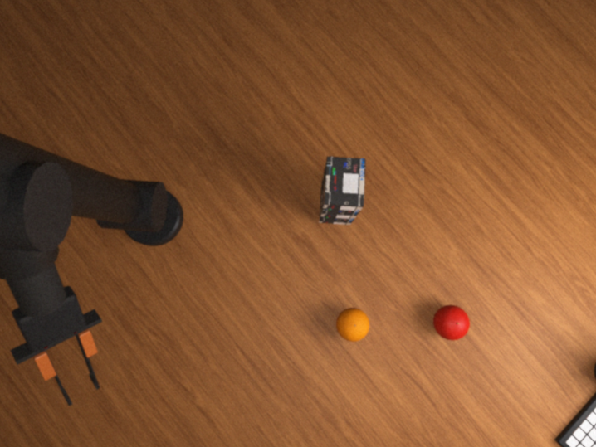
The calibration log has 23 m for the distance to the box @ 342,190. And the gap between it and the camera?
That 23 m doesn't fit this picture. I'd estimate 0.73 m.
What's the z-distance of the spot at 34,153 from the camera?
0.45 m
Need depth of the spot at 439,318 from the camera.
0.84 m
